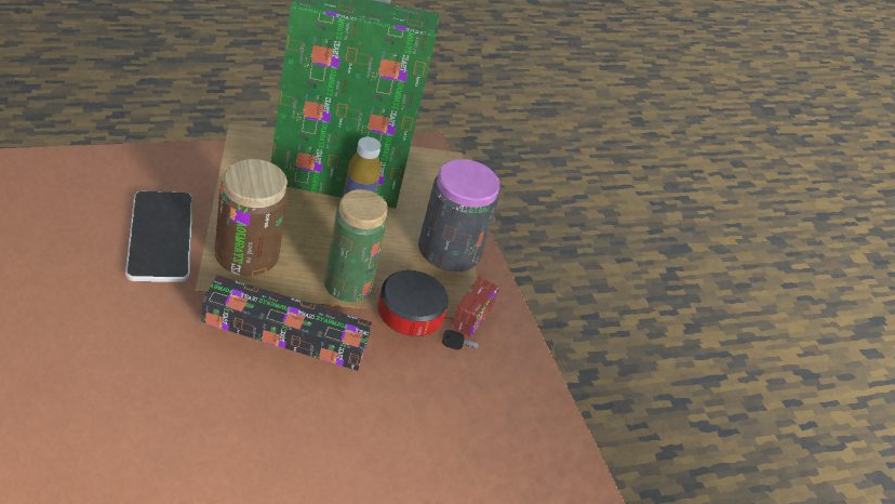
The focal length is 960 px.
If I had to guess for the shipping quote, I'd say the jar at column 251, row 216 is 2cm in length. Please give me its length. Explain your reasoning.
Depth ≈ 119.6 cm
Edge pixels: (242, 274), (258, 160)
Apparent size = √((258 - 242)² + (274 - 160)²) = 115 px
Actual size = depth × apparent size / focal length = 119.6 × 115 / 960 = 14.3 cm
